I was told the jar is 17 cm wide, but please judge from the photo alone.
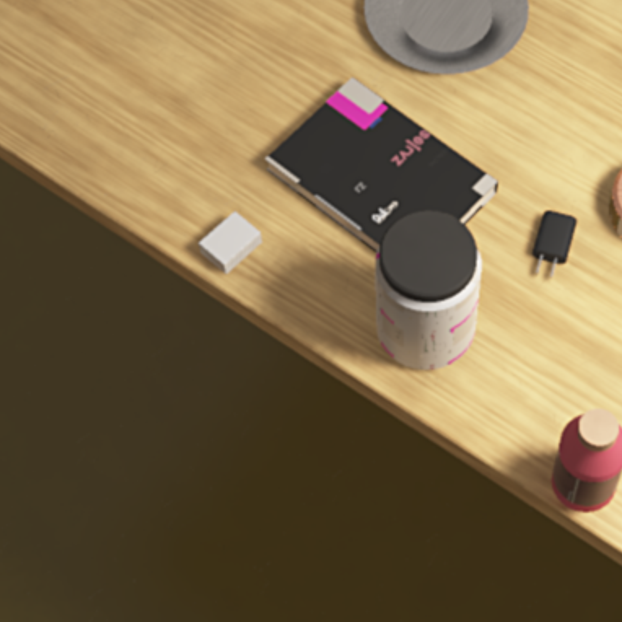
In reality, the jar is 8 cm wide.
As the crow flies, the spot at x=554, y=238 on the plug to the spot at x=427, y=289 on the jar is 20 cm.
